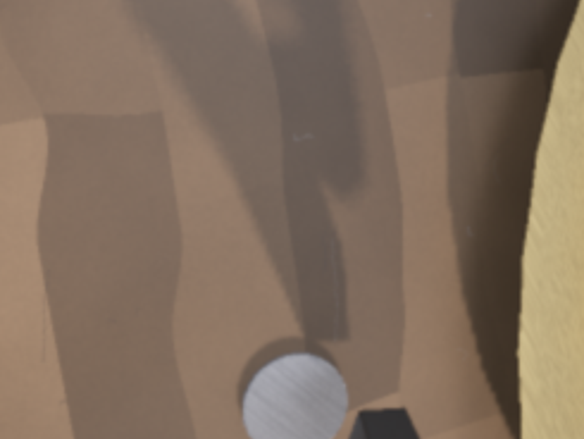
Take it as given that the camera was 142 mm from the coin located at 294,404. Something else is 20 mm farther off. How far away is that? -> 162 mm
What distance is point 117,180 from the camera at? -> 133 mm
